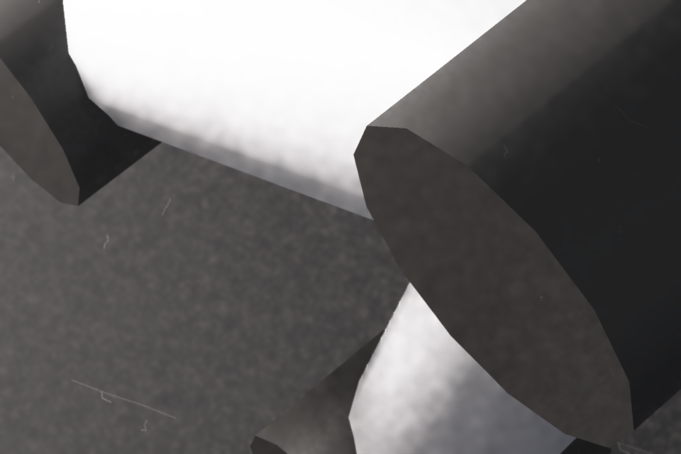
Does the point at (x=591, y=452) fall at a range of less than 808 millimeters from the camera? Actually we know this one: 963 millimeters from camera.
No.

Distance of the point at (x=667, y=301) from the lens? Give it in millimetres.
552 millimeters.

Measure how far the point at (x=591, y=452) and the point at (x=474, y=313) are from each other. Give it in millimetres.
365 millimeters.

